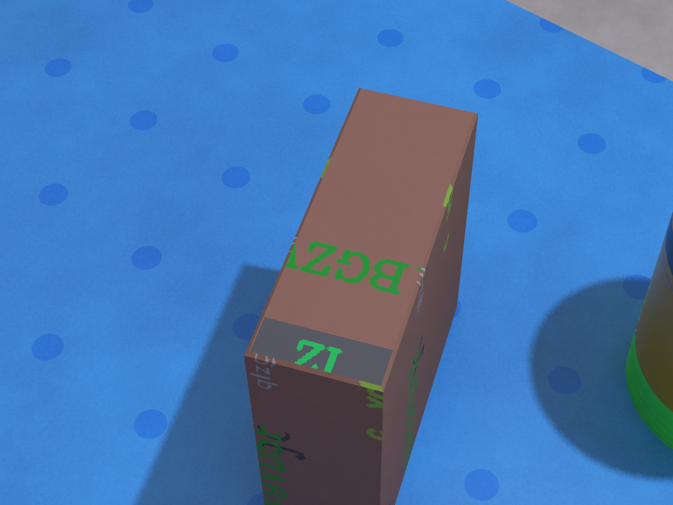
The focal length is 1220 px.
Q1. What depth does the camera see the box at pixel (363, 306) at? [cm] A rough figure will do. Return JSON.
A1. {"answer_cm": 26}

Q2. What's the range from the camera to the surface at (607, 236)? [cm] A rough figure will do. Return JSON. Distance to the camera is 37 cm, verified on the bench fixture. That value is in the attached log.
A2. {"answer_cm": 37}

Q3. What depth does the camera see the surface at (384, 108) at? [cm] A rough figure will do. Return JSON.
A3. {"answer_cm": 29}

